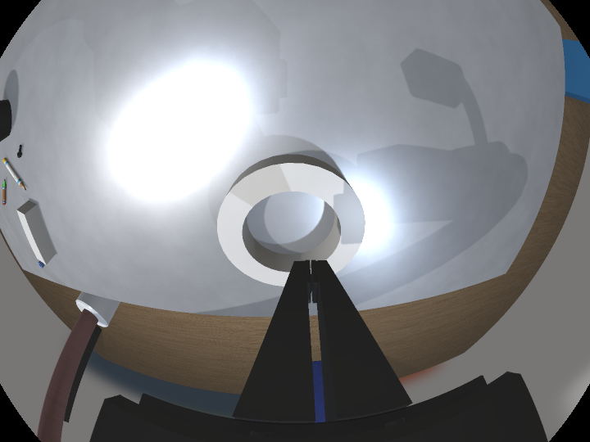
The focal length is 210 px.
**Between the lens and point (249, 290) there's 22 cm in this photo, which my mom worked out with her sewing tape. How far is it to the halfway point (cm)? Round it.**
11 cm.

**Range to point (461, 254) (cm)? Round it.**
21 cm.

